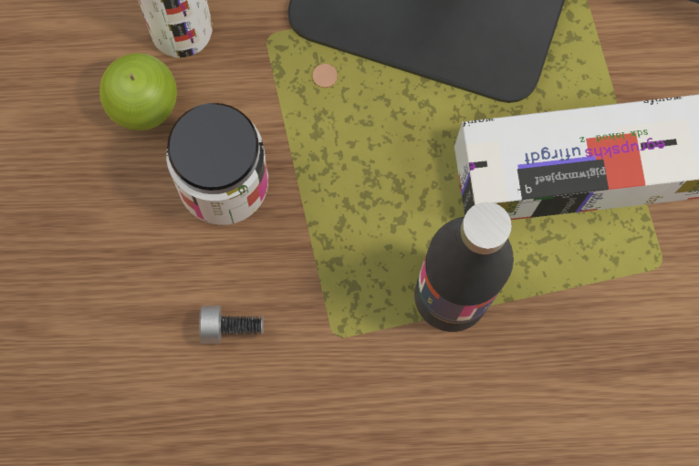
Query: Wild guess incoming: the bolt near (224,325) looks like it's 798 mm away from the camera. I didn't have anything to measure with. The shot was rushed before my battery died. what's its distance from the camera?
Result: 984 mm
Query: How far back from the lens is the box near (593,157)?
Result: 976 mm
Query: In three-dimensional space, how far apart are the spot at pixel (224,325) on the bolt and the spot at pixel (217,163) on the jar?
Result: 135 mm
